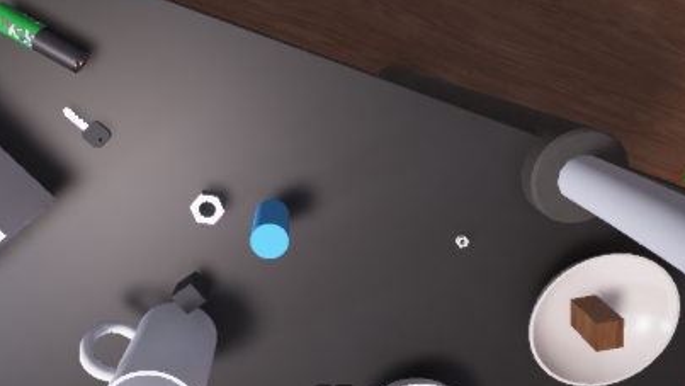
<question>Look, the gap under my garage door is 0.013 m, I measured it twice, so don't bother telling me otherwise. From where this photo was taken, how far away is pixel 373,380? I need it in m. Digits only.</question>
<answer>0.494</answer>
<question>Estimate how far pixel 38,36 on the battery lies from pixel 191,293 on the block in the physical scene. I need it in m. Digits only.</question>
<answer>0.248</answer>
